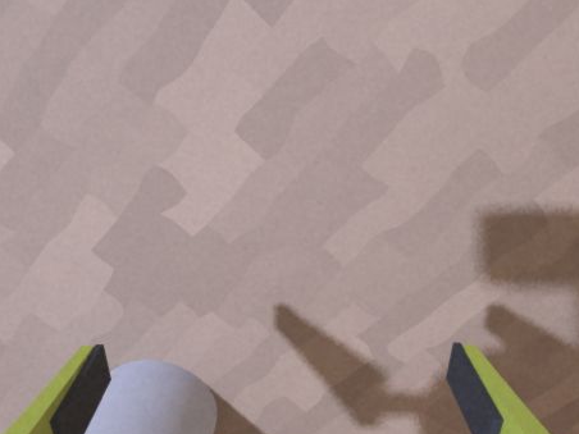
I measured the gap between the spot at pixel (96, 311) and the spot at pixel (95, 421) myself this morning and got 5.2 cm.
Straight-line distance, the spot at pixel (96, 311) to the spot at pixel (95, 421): 5.2 cm.
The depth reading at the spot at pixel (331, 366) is 22.3 cm.
